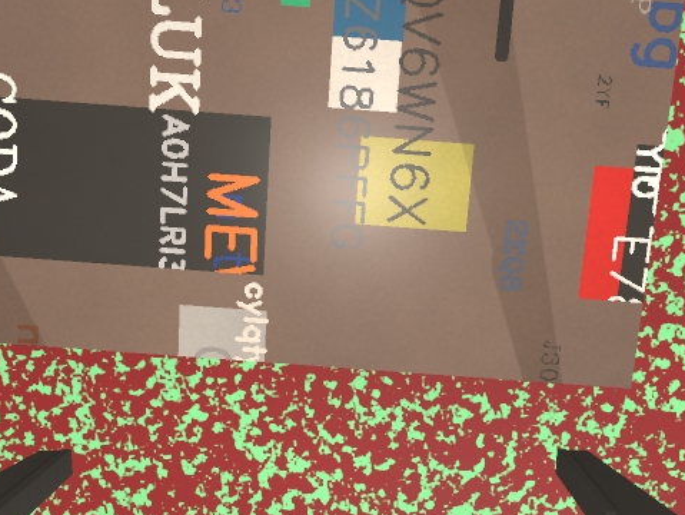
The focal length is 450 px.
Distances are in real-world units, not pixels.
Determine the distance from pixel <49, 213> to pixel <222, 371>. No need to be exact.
6 centimetres

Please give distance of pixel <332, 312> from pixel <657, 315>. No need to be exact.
9 centimetres

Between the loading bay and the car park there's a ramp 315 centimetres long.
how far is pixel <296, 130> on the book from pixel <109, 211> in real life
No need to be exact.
4 centimetres

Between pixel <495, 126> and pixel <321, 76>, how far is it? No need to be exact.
4 centimetres

